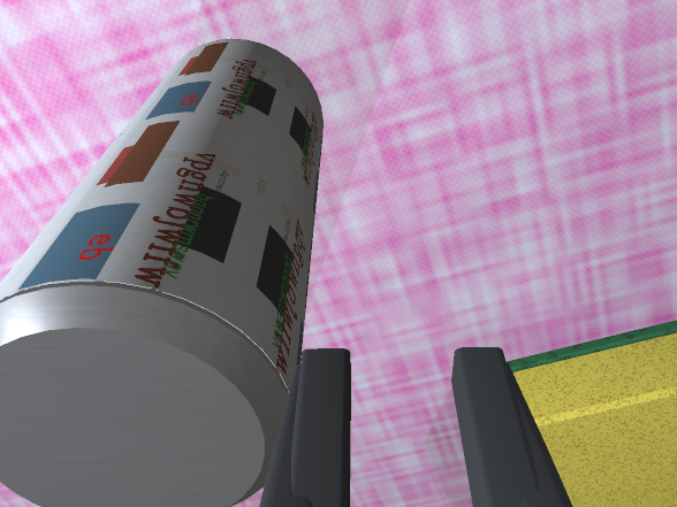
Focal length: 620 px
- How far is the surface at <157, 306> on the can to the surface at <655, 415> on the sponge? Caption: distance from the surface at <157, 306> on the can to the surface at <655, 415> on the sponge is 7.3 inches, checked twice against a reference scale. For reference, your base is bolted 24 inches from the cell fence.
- 7.3 inches
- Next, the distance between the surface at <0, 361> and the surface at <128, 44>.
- 4.7 inches
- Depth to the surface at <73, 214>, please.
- 3.6 inches
